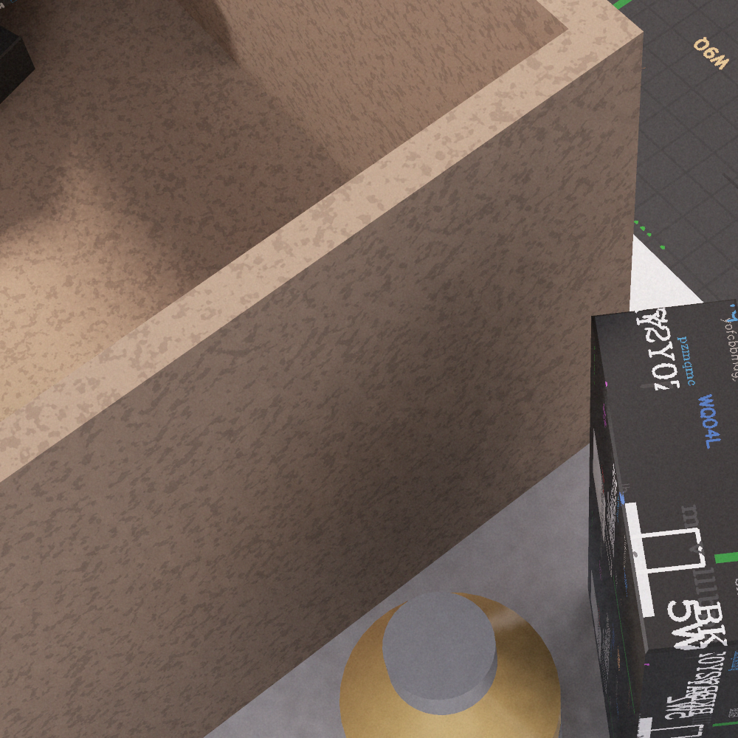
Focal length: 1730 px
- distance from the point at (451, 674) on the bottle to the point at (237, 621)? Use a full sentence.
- The straight-line distance between the point at (451, 674) on the bottle and the point at (237, 621) is 11.4 cm.
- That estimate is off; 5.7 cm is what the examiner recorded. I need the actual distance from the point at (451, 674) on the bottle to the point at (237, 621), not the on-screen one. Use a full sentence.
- In the real scene, the point at (451, 674) on the bottle and the point at (237, 621) are separated by 5.7 cm, point to point.
